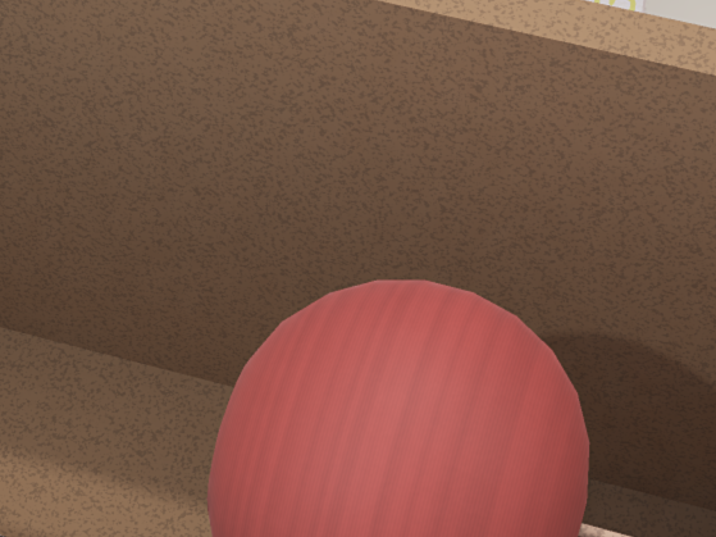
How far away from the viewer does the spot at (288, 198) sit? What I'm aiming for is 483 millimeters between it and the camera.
~442 millimeters
